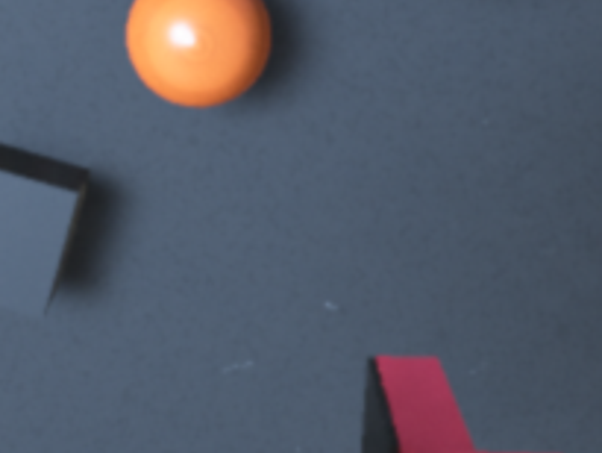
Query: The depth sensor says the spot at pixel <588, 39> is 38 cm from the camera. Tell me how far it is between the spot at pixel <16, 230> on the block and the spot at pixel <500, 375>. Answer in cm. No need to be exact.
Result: Straight line: 21 cm.
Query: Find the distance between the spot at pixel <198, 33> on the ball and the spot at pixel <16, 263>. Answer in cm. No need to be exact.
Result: I get 11 cm.
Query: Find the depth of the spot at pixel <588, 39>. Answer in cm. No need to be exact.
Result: Depth: 38 cm.
